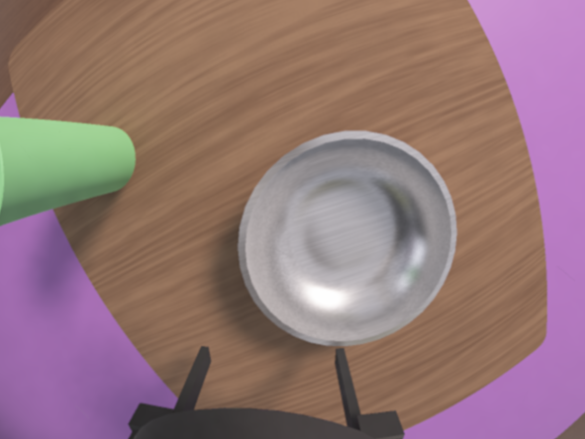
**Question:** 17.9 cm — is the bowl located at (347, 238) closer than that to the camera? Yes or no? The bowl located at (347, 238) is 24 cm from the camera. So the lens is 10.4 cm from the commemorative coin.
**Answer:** no

